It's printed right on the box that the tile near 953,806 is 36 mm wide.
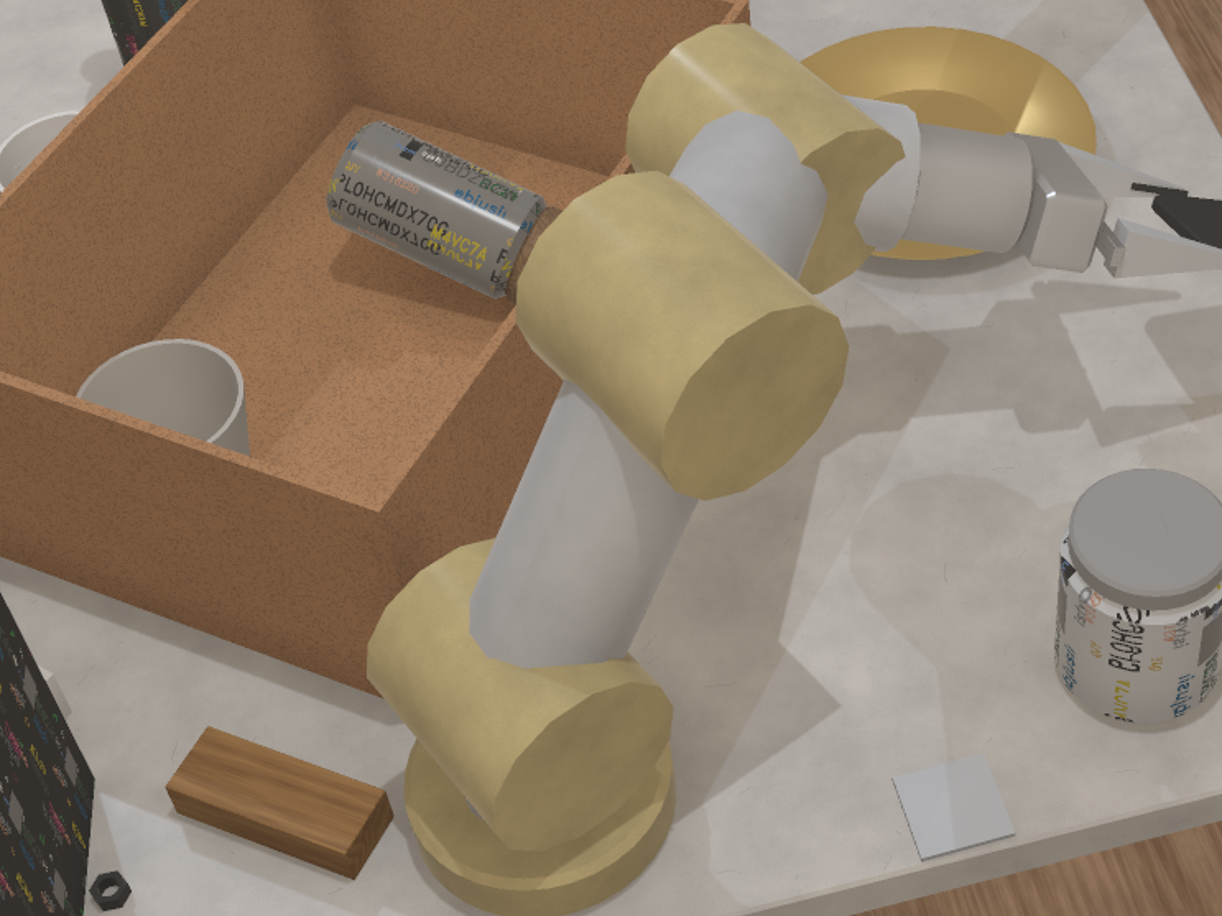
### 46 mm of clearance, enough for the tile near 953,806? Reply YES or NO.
YES

